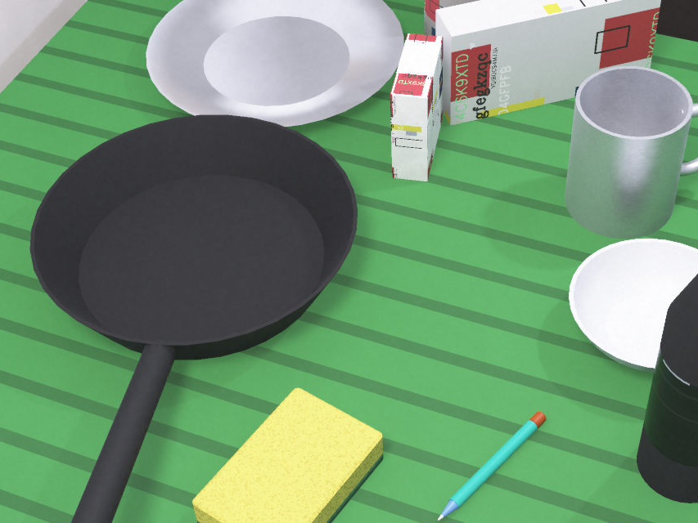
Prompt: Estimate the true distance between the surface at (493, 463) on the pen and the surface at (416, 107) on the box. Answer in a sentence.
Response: Between the surface at (493, 463) on the pen and the surface at (416, 107) on the box, the distance is 28.9 centimetres.

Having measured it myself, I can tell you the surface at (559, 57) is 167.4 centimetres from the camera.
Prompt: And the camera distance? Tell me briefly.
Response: The surface at (559, 57) is at a depth of 167.4 centimetres.

